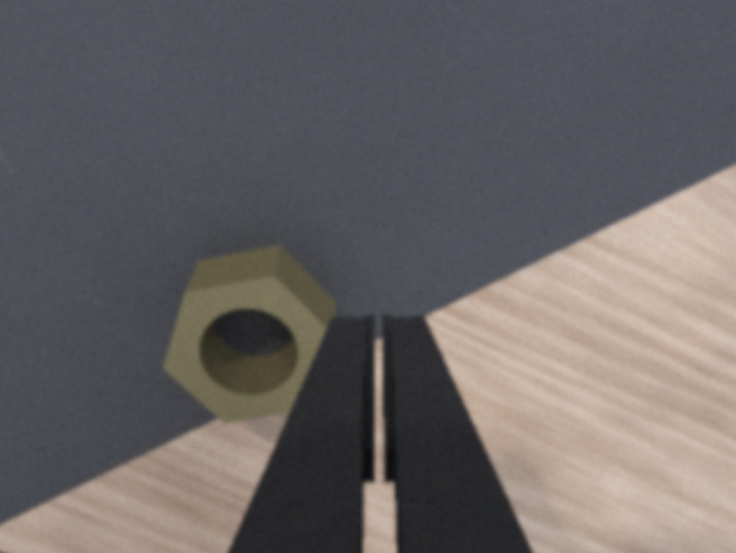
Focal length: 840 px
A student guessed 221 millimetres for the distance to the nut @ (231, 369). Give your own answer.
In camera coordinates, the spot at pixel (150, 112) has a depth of 172 millimetres.
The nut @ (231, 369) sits 188 millimetres from the camera.
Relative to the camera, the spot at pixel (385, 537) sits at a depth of 220 millimetres.
